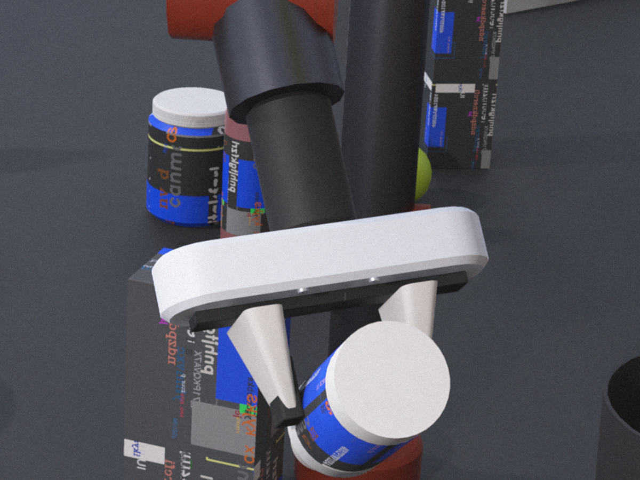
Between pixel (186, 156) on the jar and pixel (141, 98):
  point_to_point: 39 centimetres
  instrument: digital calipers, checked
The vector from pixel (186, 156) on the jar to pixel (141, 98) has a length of 39 centimetres.
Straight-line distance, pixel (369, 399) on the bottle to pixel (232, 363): 58 centimetres.
